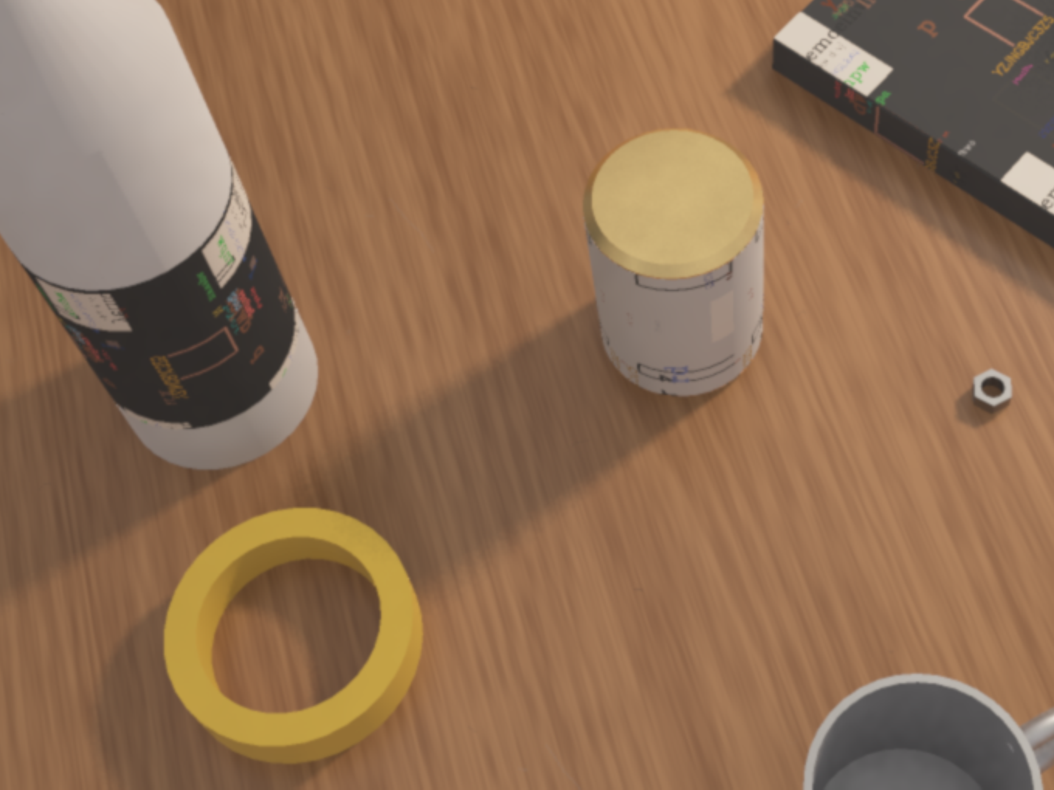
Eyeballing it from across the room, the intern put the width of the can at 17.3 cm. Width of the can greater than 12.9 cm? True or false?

false

